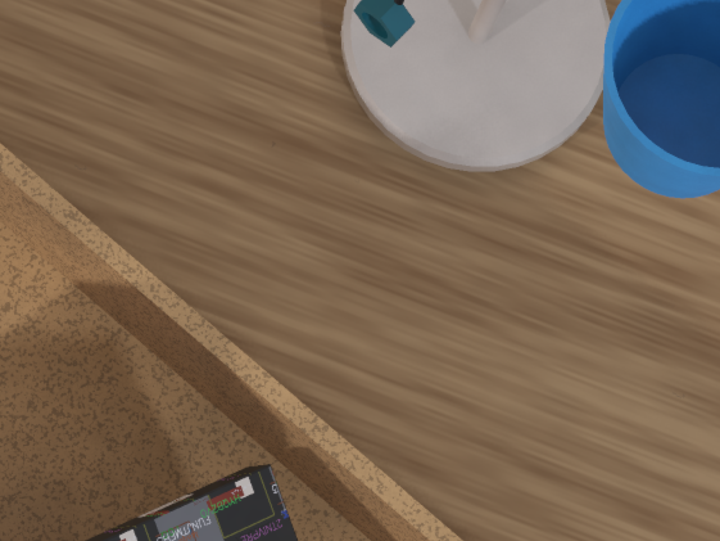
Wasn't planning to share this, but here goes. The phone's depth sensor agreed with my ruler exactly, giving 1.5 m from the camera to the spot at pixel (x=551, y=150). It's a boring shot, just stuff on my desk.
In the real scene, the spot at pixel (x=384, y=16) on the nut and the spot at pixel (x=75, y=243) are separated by 0.2 m, point to point.
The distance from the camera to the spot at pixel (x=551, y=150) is 1.5 m.
